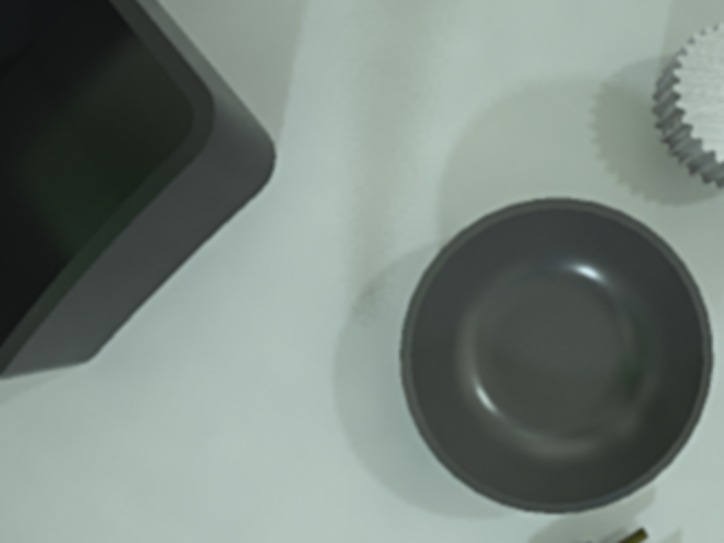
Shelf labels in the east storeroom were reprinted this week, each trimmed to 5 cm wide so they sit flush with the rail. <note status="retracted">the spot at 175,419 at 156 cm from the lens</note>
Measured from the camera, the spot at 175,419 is 20 cm away.
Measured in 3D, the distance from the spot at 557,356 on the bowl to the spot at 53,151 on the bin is 19 cm.
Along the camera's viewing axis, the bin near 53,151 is 22 cm out.
